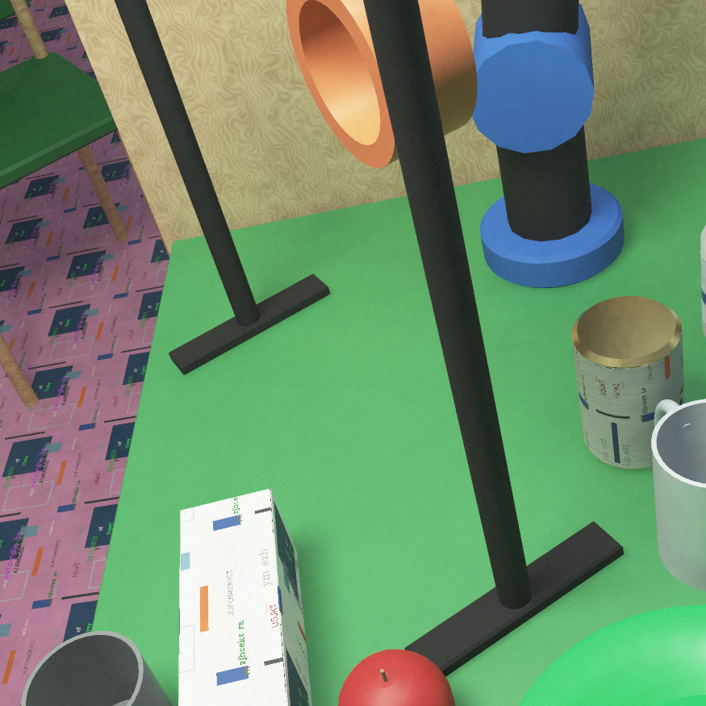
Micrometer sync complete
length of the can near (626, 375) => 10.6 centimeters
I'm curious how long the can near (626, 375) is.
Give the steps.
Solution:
Actual size ~ 10.6 cm, as given
Answer: 10.6 cm
